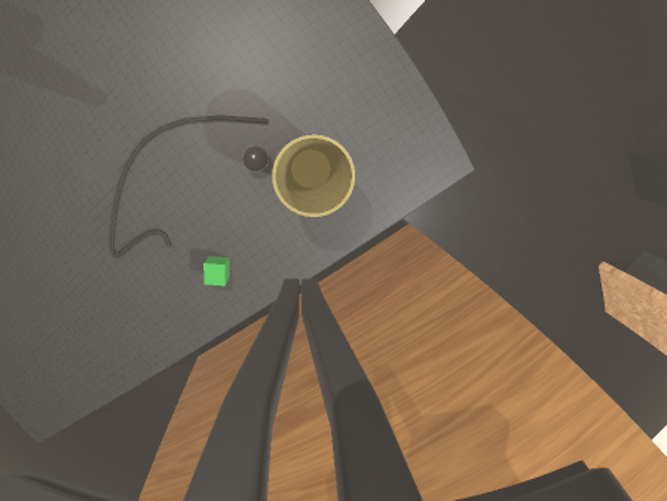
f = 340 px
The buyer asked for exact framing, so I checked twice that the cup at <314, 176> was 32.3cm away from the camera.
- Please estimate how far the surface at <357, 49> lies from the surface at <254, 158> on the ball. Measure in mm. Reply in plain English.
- I get 146 millimeters.
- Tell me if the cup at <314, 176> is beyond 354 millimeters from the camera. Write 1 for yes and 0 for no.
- 0
